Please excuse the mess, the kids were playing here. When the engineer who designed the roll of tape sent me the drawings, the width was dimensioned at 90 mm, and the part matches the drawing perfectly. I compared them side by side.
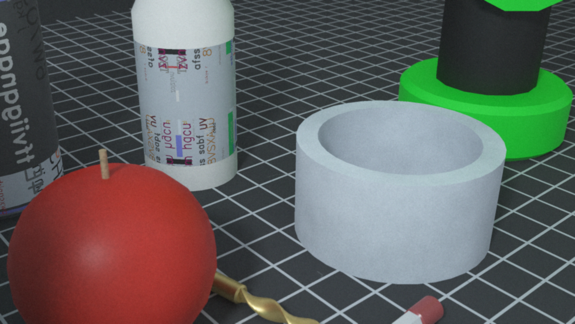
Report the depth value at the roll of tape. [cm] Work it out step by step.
Real size ≈ 9.0 cm (your figure)
Edge pixels: (295, 180), (496, 203)
Size in pixels = √((496 - 295)² + (203 - 180)²) = 202 px
Focal length ≈ 650 px
Depth = focal length · real size / size in pixels = 650 · 9.0 / 202 = 29.0 cm
